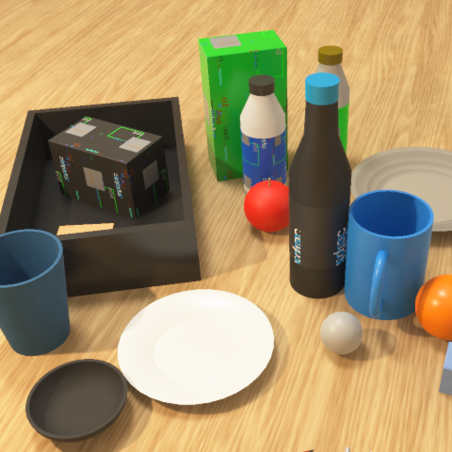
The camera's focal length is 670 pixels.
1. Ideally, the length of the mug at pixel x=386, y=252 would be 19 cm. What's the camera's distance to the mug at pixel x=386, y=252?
about 61.9 cm
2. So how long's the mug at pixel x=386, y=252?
about 13 cm
